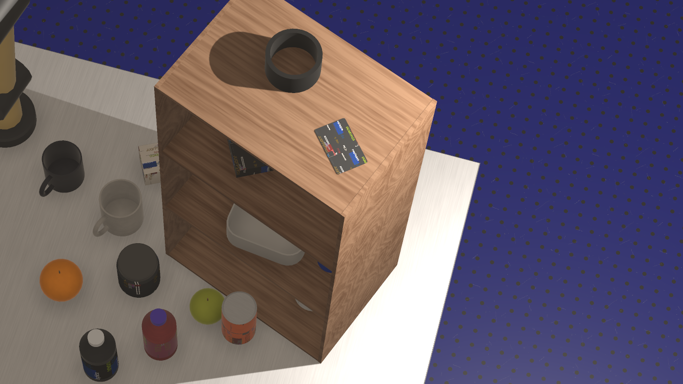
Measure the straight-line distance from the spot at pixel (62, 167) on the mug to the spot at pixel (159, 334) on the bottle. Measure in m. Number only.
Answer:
0.46
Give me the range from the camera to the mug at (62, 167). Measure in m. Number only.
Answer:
3.6
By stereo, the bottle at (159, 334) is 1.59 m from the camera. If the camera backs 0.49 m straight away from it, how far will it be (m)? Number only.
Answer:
2.08
